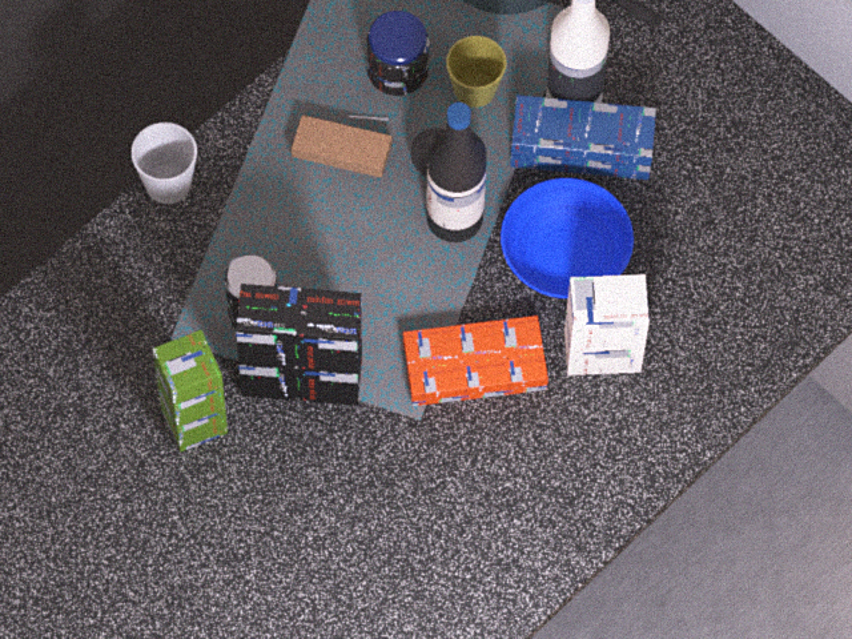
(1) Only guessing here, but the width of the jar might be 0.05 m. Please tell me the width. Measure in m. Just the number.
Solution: 0.08
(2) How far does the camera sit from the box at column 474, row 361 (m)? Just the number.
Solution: 4.76
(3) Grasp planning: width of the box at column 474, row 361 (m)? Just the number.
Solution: 0.1
